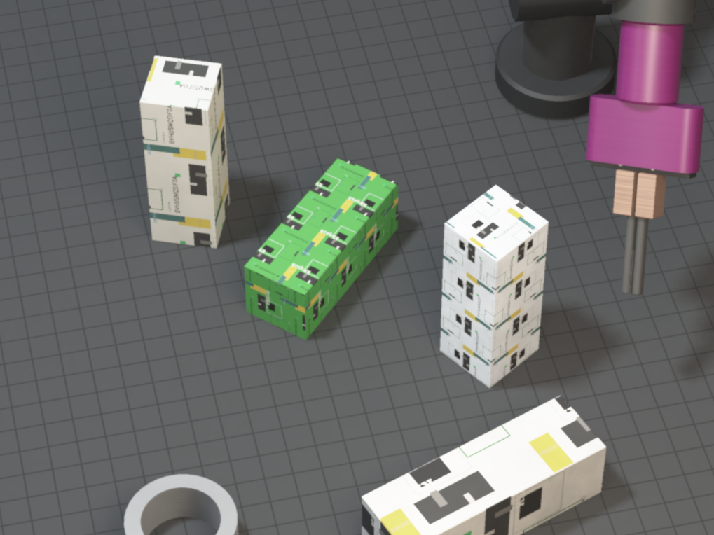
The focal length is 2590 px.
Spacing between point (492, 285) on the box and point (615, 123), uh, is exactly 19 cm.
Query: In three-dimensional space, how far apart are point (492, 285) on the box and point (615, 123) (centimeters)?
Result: 19 cm
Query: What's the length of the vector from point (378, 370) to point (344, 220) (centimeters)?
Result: About 16 cm
